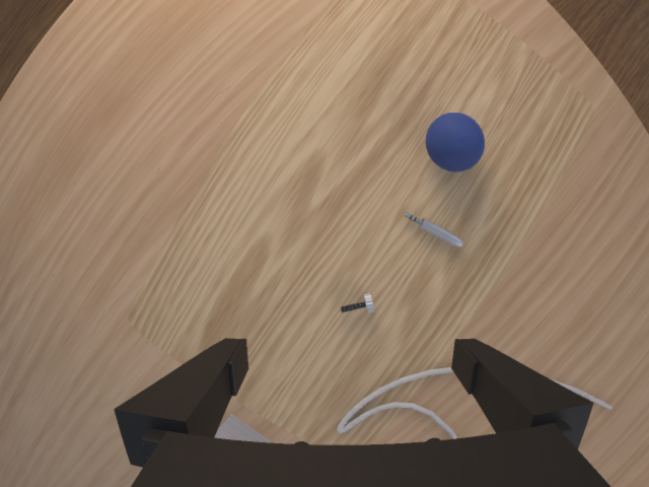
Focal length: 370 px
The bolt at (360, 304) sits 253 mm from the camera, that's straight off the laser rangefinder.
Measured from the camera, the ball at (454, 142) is 210 mm away.
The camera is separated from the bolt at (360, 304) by 253 mm.
